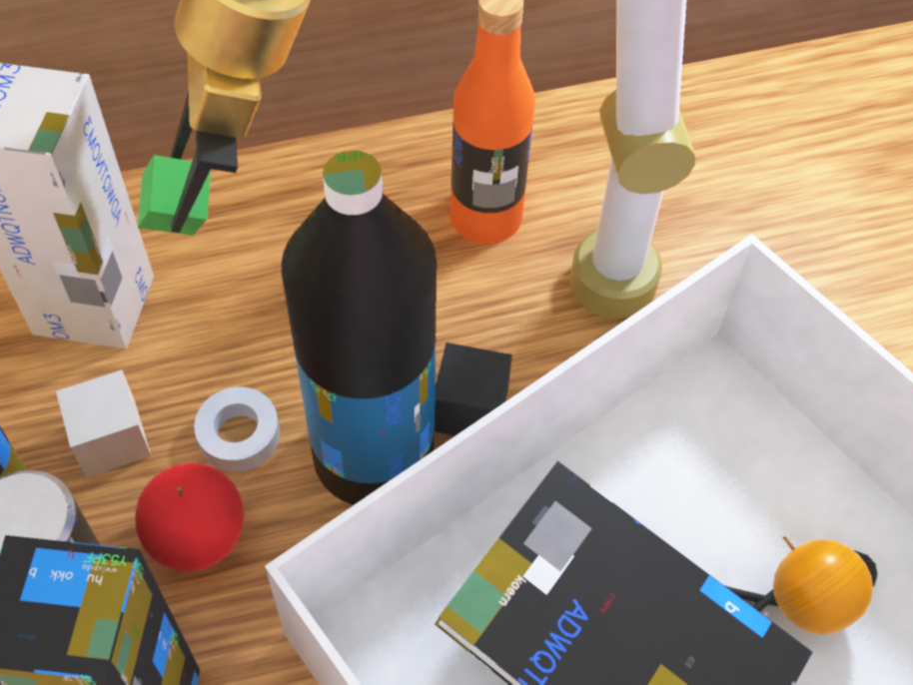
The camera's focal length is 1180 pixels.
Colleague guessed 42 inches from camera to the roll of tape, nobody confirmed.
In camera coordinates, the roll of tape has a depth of 34.1 inches.
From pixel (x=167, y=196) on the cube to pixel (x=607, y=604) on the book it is 14.8 inches.
